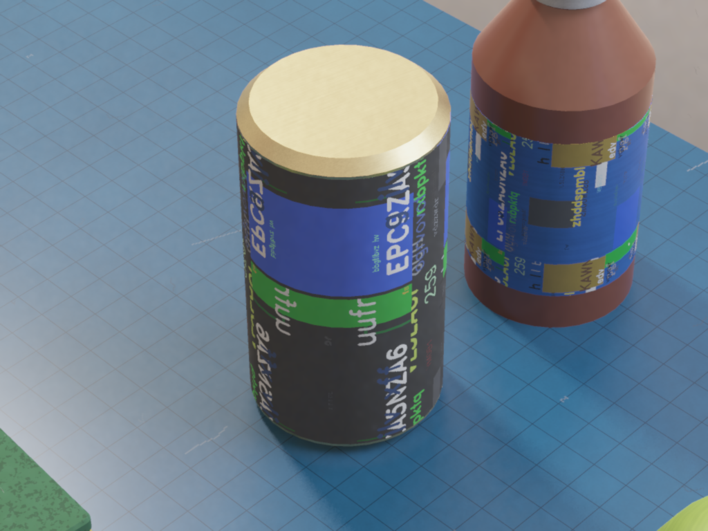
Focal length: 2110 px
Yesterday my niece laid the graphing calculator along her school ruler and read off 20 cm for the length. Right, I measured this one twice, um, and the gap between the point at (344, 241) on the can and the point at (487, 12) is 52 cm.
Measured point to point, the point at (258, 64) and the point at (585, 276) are 21.3 cm apart.
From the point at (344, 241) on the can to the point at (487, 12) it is 52 cm.
